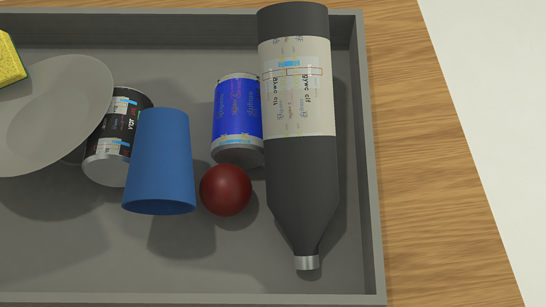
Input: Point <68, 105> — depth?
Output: ~697 mm
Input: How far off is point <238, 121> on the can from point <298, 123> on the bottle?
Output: ~91 mm
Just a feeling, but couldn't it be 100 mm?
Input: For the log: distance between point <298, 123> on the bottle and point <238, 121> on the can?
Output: ~91 mm
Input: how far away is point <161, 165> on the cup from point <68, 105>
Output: ~196 mm
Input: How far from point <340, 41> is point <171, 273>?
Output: ~408 mm
